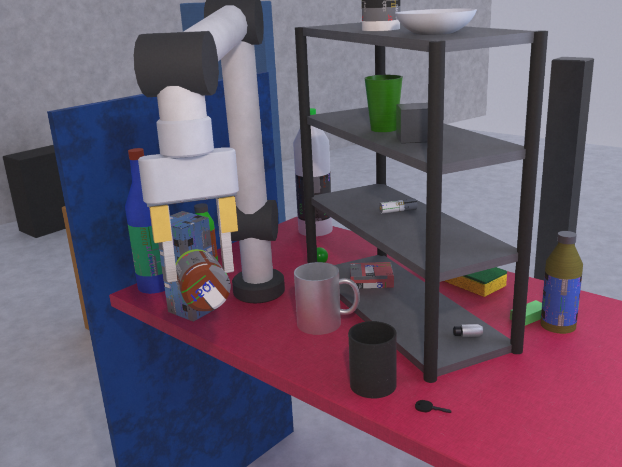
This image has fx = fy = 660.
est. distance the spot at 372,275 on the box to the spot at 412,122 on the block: 0.39 m.
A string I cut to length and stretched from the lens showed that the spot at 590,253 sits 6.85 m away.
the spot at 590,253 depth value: 6.85 m.
